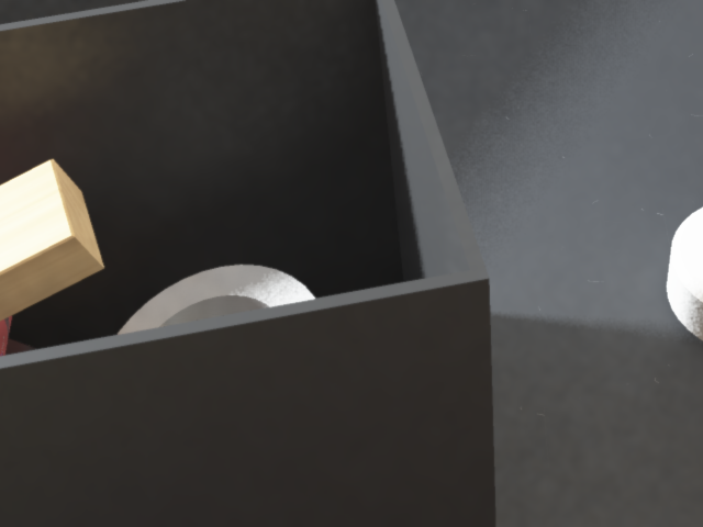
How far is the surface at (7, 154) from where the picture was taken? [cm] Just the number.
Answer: 53.9
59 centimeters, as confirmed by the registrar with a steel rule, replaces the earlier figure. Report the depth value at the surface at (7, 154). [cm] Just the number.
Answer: 59
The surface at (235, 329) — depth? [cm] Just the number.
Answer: 39.4
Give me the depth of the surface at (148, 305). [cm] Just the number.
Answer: 58.4
